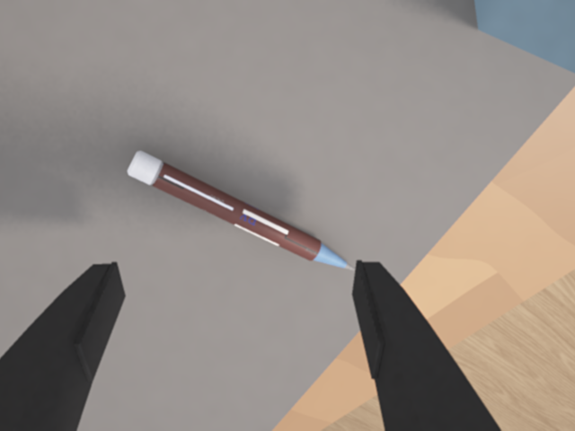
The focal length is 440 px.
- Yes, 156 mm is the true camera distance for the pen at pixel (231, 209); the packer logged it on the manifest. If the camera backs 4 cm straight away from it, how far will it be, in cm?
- That would be 19.6 cm.
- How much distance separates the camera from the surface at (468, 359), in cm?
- The camera is 144.9 cm from the surface at (468, 359).
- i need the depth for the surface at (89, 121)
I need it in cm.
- The depth is 14.3 cm.
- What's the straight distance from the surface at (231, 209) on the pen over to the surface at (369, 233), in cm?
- 5.8 cm
